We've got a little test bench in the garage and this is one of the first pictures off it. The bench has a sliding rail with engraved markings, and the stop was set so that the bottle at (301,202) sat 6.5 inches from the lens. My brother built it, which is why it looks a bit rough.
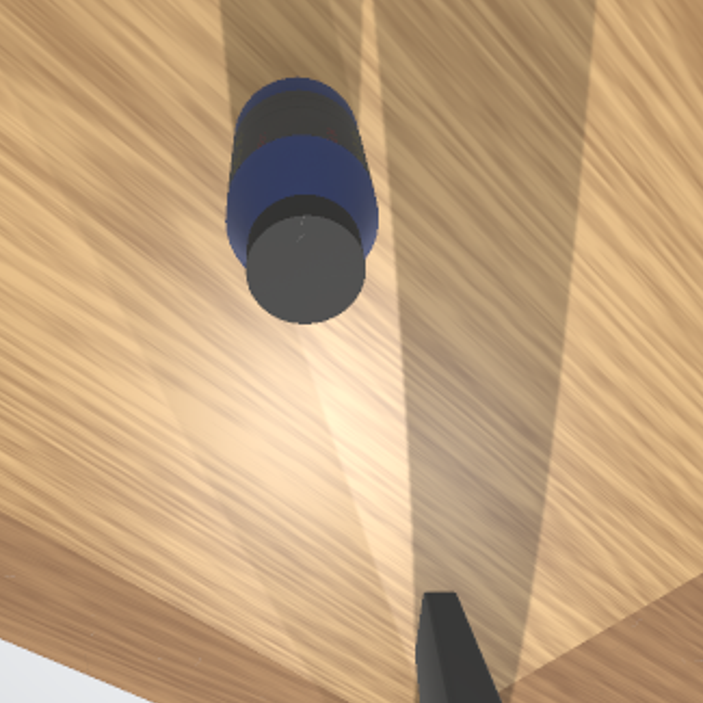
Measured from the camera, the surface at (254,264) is 6.5 inches away.
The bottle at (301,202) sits 6.5 inches from the camera.
